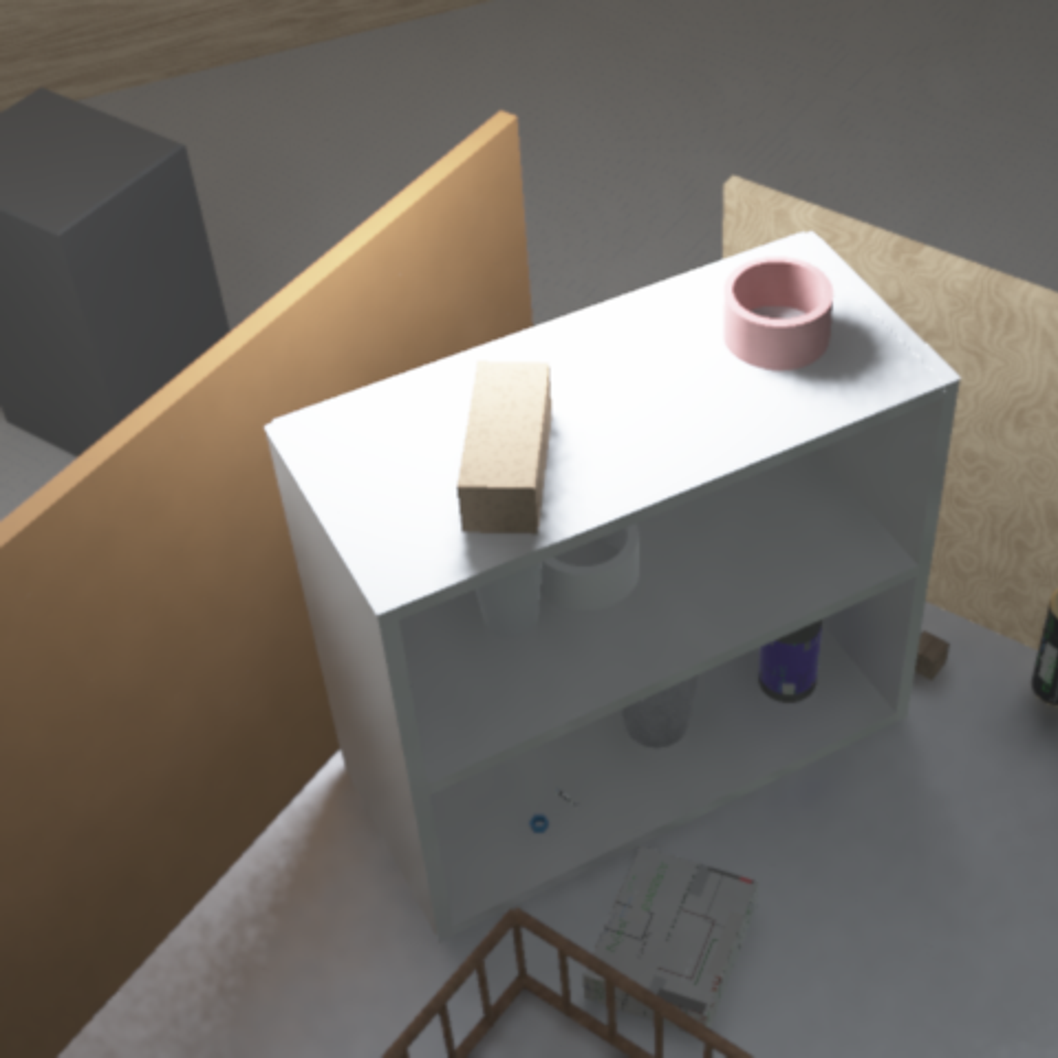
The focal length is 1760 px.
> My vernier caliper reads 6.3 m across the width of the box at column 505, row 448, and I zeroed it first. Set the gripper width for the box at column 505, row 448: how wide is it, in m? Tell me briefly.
It looks closer to 0.06 m, so I'd double-check that 6.3 m.
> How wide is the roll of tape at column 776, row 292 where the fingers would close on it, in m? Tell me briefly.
Maybe 0.09 m.
